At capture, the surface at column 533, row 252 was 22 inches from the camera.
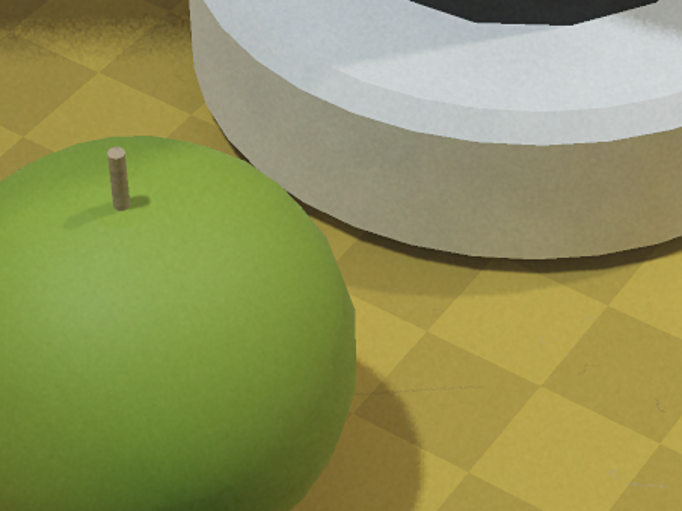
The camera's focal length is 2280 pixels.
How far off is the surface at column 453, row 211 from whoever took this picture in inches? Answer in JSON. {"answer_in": 21.8}
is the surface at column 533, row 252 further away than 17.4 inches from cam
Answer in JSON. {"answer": true}
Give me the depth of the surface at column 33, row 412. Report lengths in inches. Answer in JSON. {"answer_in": 17.5}
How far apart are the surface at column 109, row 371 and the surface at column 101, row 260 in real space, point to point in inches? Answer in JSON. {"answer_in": 0.9}
